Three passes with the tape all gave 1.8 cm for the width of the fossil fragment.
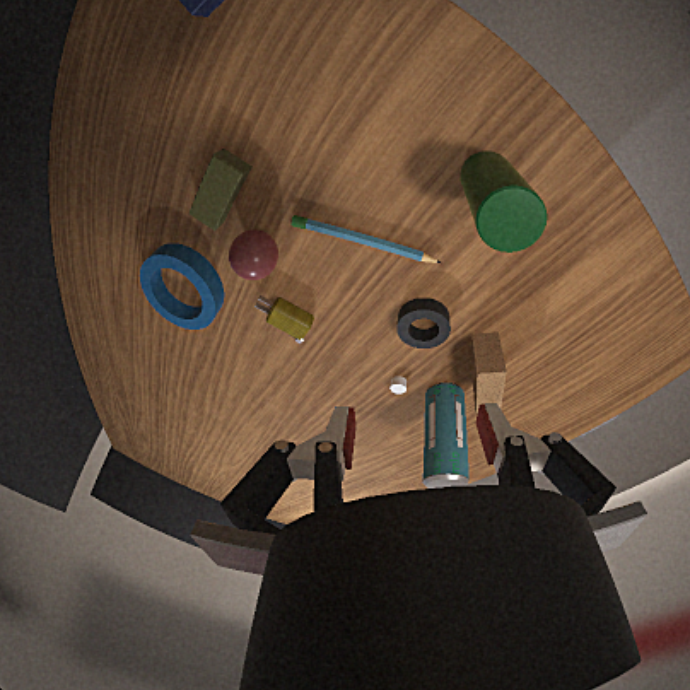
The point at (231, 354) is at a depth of 45.1 cm.
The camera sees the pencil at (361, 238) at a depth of 27.5 cm.
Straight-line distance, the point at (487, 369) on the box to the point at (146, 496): 142.4 cm.
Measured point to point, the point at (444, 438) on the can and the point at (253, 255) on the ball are 27.8 cm apart.
